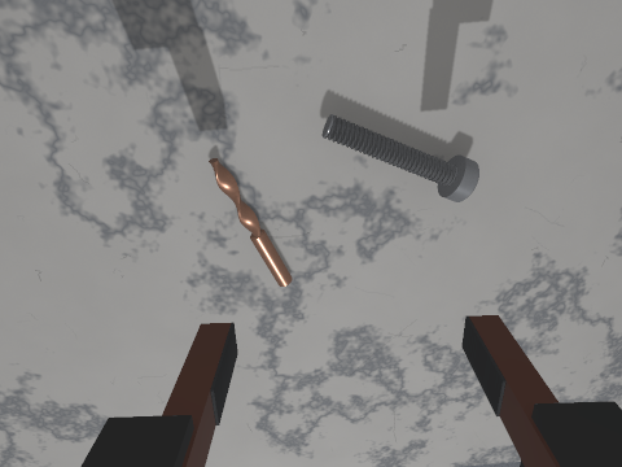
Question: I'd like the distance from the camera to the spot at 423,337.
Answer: 286 millimetres

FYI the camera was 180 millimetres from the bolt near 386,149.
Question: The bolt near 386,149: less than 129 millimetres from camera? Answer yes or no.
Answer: no

